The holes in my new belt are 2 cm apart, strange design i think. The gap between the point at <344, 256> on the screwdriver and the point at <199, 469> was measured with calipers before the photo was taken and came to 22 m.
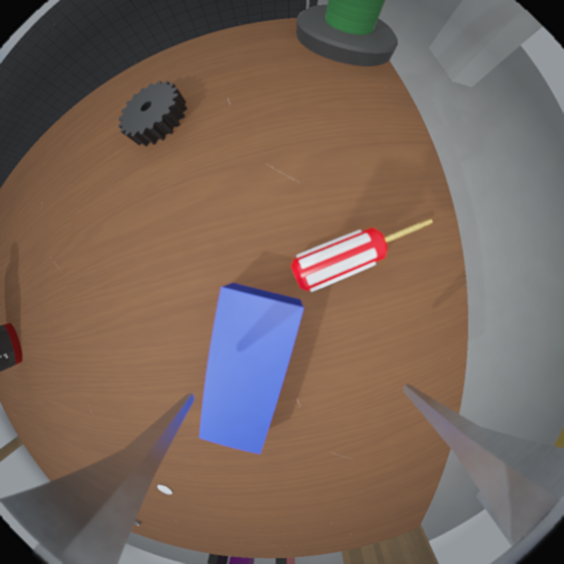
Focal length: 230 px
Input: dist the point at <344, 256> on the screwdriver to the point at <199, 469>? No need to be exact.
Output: That 22 m doesn't fit this picture. I'd estimate 22 cm.
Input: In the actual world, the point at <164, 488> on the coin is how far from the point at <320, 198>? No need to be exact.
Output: It comes to 33 cm.
